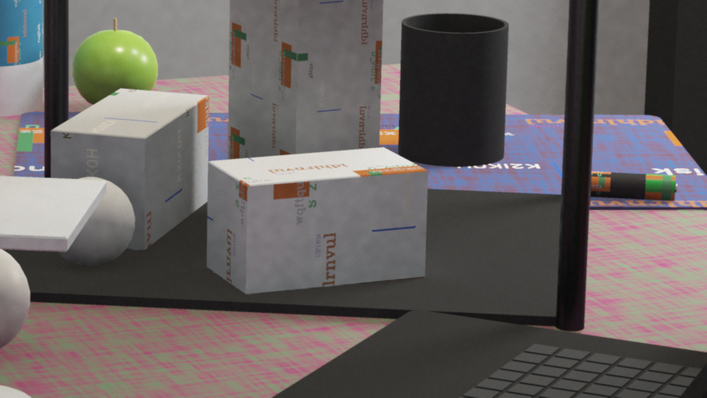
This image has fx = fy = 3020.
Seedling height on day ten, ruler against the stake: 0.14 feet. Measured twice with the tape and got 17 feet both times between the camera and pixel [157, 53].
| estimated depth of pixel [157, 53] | 17 feet |
